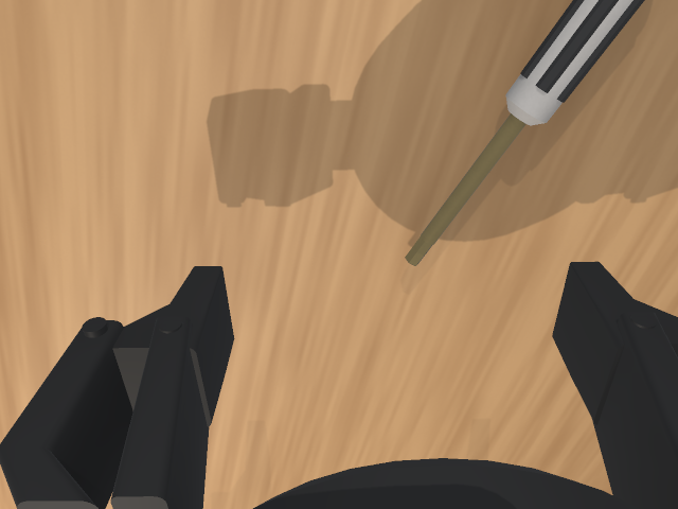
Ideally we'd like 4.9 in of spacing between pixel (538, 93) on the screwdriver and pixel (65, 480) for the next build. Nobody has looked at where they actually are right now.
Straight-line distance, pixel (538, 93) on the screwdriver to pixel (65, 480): 5.5 in.
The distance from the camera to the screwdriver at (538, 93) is 6 in.
